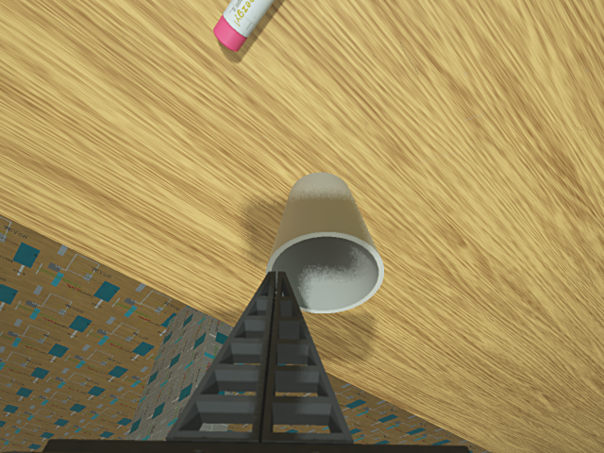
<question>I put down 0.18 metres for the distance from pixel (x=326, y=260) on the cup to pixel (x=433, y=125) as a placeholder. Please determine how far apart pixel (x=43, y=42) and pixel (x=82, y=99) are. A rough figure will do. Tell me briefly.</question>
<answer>Just about 0.03 metres.</answer>
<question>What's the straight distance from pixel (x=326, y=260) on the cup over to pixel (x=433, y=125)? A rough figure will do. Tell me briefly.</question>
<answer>roughly 0.11 metres</answer>
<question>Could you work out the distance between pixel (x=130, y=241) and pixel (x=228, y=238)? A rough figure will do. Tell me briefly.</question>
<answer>That's roughly 0.08 metres.</answer>
